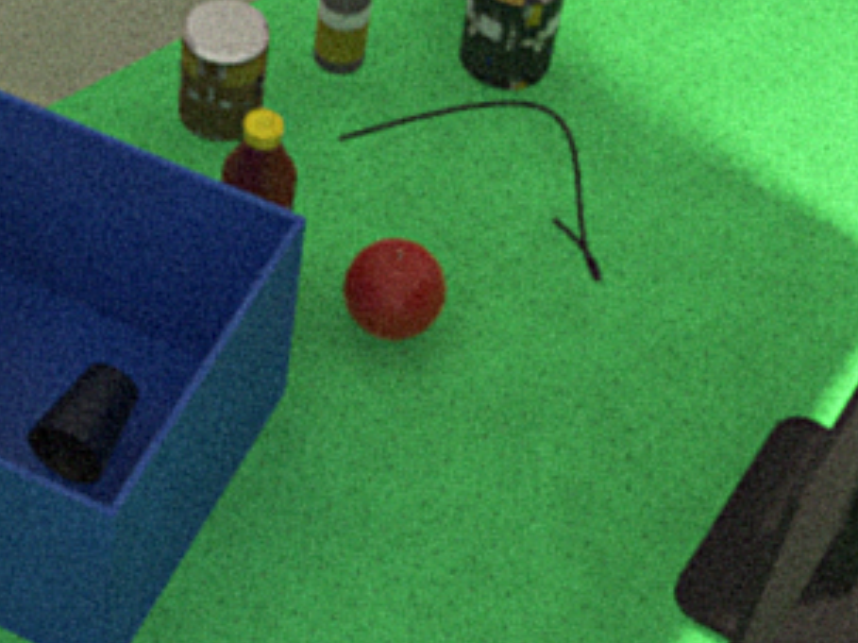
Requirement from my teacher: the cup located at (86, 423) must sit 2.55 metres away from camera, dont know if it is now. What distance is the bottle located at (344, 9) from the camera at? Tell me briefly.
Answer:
2.22 metres, roughly.
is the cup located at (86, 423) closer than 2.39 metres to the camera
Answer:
yes
